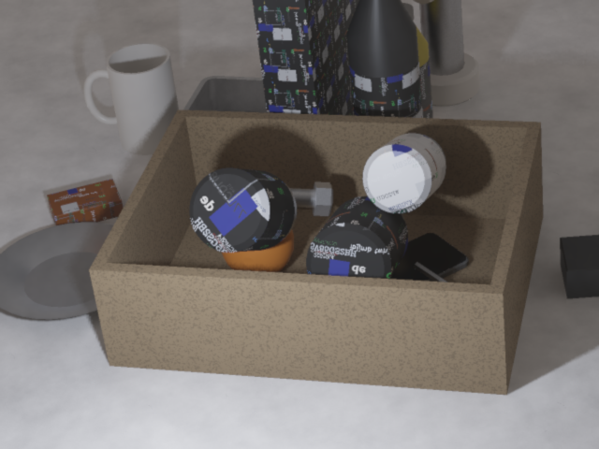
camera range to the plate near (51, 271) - 6 feet
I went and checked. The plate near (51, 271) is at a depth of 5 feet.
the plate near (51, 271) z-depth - 5 feet
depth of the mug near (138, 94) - 5 feet
